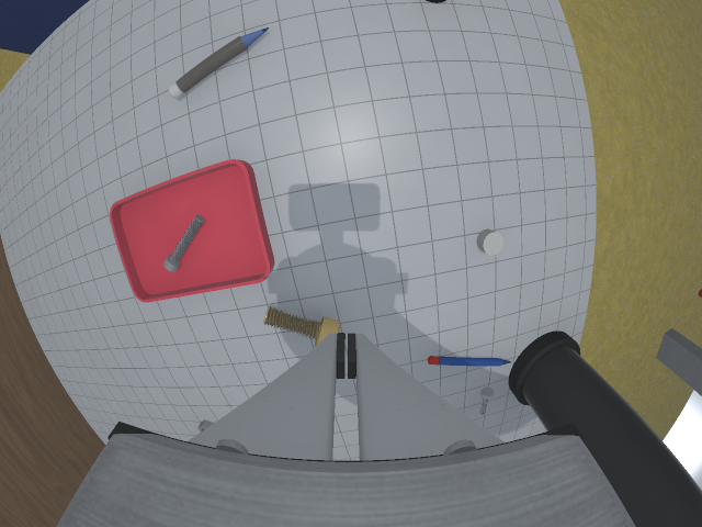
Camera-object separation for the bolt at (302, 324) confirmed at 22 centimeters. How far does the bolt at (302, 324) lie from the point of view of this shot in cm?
22 centimeters

